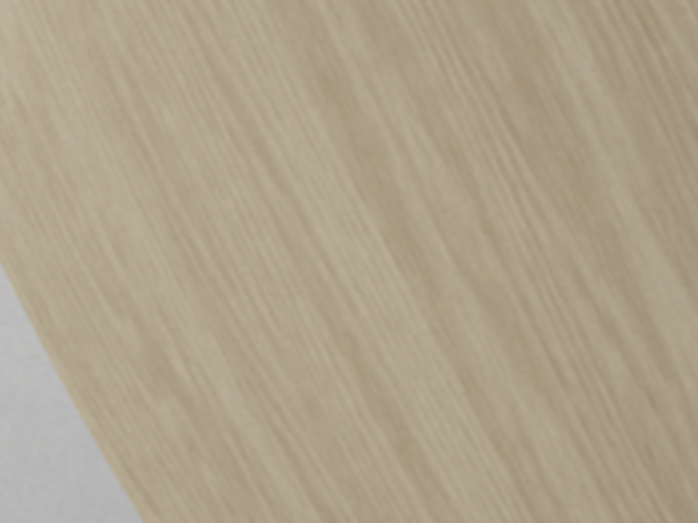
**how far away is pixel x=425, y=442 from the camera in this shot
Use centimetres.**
27.1 cm or so.

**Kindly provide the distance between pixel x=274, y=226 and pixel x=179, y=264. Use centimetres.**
Straight line: 3.8 cm.

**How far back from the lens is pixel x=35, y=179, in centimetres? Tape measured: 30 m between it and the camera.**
About 30.4 cm, going by the photo. Is 30 m a typo?

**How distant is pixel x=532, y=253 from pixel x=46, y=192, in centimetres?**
Just about 16.4 cm.

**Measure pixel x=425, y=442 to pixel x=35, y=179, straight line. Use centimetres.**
approx 15.5 cm

